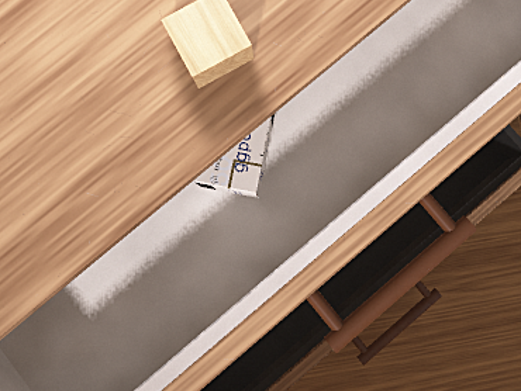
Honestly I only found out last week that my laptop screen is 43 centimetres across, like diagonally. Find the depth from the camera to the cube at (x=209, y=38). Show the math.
Physical size ~ 3.2 cm
Edge pixels: (181, 53), (239, 21)
Size in the image = sqrt((239 - 181)**2 + (53 - 21)**2) = 66 px
Focal length ~ 890 px
Distance from the camera = focal length * physical size / size in the image = 890 * 3.2 / 66 = 43.2 cm
